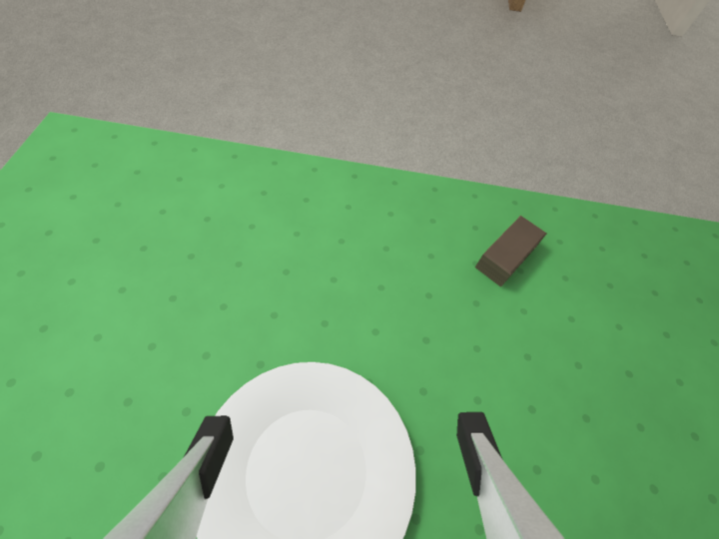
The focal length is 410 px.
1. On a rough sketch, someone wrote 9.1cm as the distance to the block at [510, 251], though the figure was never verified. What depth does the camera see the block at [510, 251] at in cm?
37.4
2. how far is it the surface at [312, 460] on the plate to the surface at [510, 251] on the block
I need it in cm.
24.5
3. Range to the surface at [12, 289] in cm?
34.1
